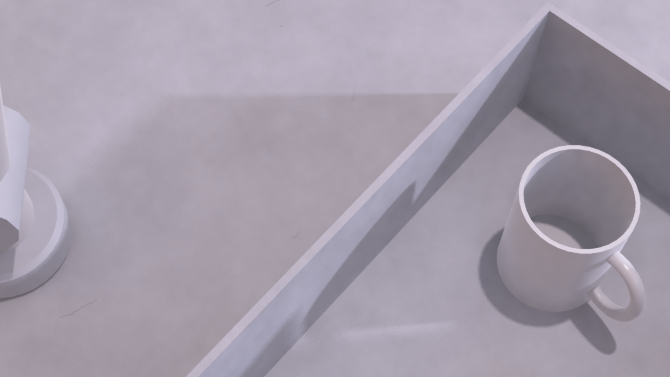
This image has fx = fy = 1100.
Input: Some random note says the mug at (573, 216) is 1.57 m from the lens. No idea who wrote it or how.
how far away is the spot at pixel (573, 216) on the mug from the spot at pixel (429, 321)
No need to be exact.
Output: 0.13 m
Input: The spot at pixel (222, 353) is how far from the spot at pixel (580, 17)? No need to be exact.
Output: 0.44 m
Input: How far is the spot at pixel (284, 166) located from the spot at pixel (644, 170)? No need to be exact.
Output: 0.27 m
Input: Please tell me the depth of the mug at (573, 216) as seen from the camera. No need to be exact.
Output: 0.81 m
